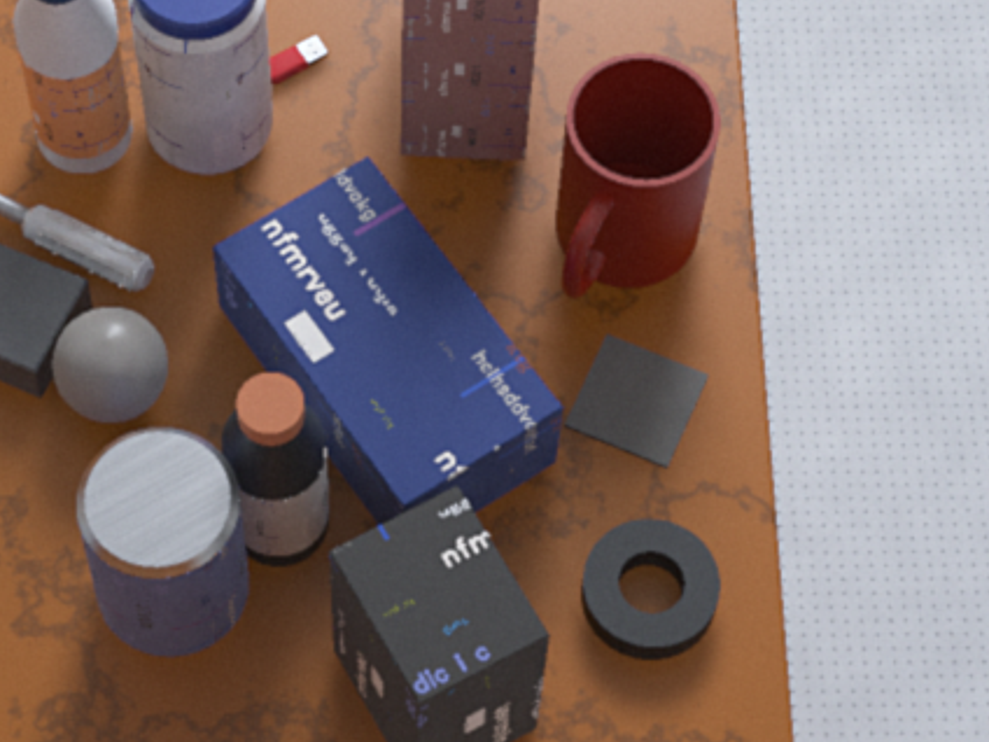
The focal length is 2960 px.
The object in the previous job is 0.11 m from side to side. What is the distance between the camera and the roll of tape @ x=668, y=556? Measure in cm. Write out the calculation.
True size ≈ 6.6 cm
Edge pixels: (581, 589), (719, 589)
Apparent size = 719 - 581 = 138 px
Depth = focal length × true size / apparent size = 2960 × 6.6 / 138 = 141.6 cm
